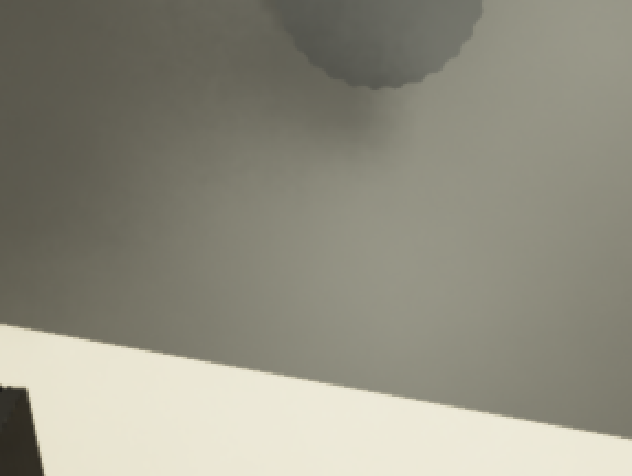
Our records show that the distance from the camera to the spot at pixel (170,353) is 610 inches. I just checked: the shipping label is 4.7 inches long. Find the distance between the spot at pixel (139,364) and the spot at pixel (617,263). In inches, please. Around 4.6 inches, point to point.
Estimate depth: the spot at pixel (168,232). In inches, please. The spot at pixel (168,232) sits about 7.2 inches away.
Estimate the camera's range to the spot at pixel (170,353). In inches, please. I think there's been a mix-up: it looks like 7.8 inches, not 610 inches.
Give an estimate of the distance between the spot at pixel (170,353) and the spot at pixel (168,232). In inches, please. They're about 1.3 inches apart.
